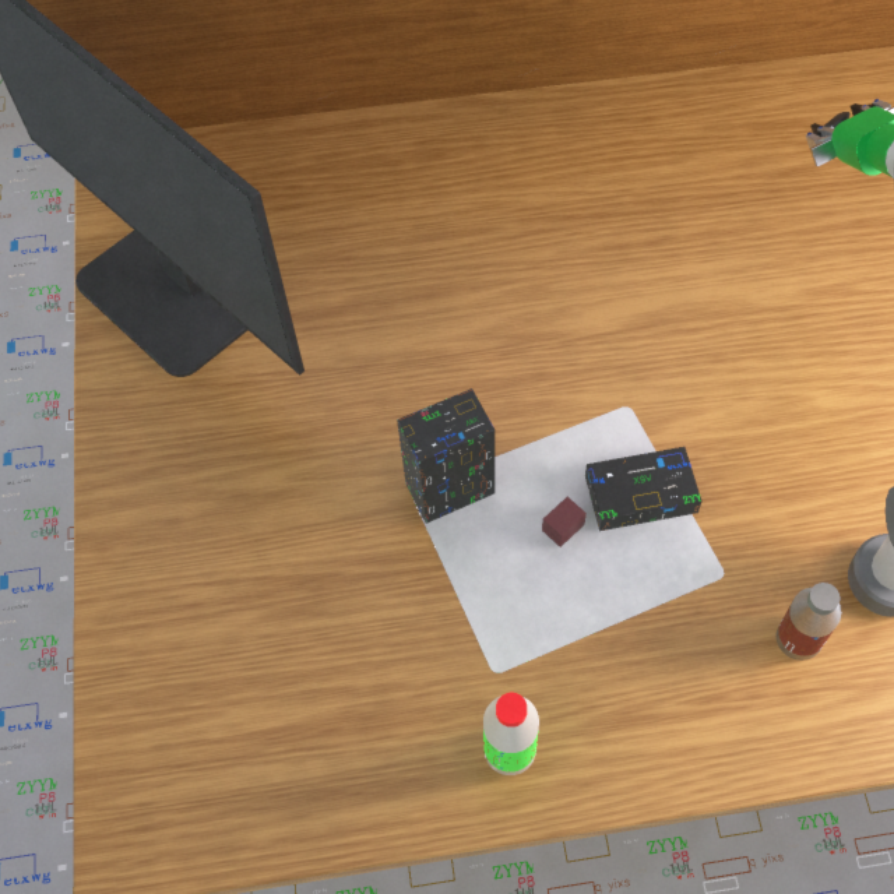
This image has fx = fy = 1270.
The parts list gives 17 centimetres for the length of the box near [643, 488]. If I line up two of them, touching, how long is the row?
It works out to 34 centimetres.
